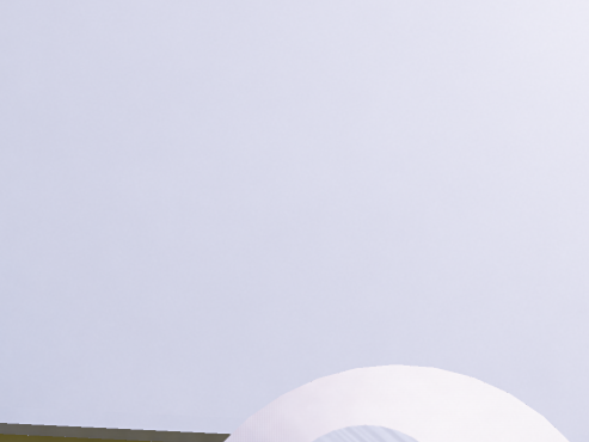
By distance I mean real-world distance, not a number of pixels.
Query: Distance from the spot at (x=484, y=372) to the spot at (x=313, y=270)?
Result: Around 58 mm
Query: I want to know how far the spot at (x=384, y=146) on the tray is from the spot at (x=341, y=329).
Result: Around 57 mm
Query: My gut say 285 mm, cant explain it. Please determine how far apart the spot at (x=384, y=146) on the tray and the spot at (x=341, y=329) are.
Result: Around 57 mm
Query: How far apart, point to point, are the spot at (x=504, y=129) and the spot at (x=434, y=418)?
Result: Around 297 mm
